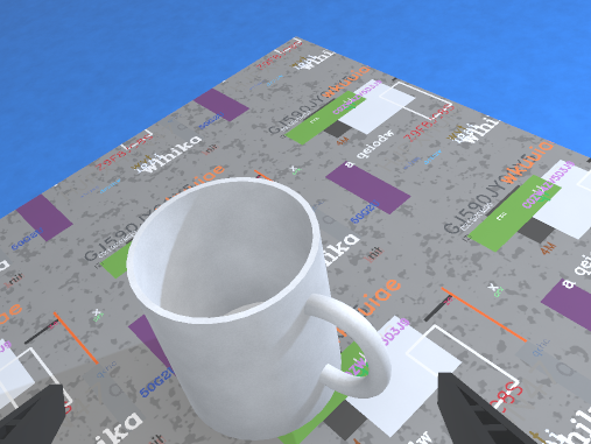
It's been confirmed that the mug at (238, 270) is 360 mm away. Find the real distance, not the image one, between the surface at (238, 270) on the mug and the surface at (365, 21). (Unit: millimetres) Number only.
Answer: 2245
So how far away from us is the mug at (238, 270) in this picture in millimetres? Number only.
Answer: 360
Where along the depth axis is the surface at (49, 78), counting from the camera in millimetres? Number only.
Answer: 2489
